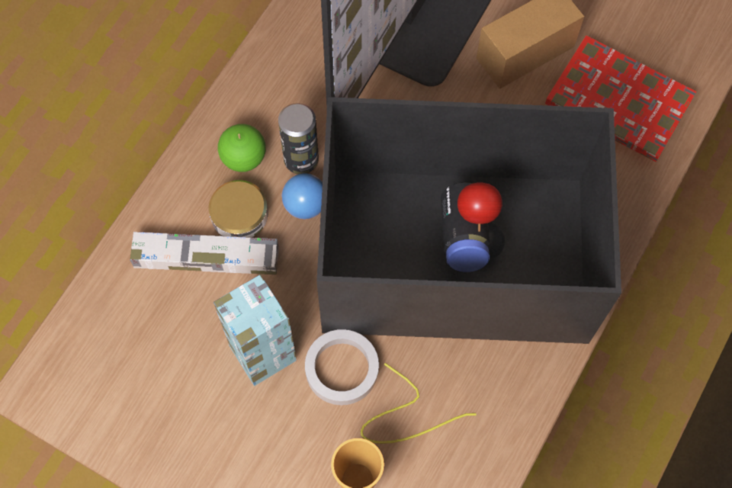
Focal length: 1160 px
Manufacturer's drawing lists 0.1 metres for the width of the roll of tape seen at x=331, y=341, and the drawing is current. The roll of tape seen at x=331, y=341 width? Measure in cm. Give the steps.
Actual size = 10.0 cm (as stated)
There's nothing to calculate: the width is 10.0 cm.
